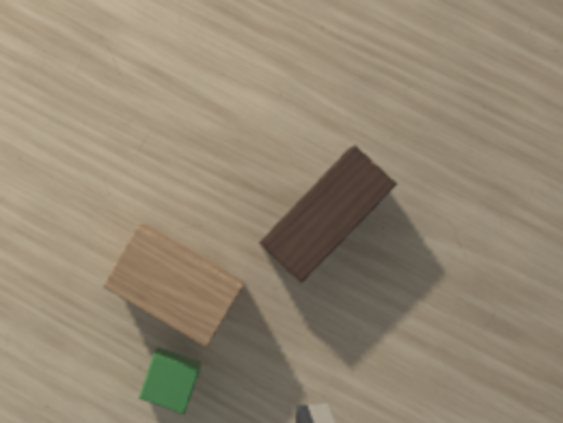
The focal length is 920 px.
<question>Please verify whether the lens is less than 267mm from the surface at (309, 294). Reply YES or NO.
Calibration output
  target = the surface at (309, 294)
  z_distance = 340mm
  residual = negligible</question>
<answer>NO</answer>
